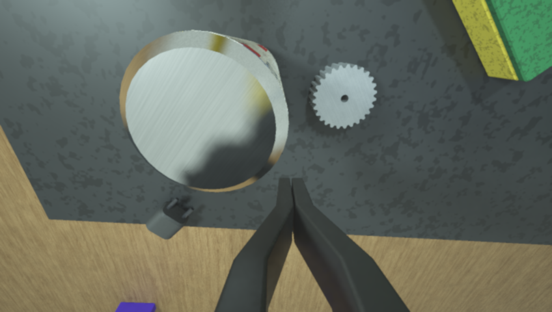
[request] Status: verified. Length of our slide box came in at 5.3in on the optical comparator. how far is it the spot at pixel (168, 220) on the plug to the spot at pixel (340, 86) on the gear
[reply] 8.3in
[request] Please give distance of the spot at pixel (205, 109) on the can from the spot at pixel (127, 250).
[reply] 57.4in
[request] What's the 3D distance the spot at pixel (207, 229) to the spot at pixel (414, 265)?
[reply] 47.1in
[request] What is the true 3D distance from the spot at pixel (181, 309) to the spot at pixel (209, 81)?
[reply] 71.6in
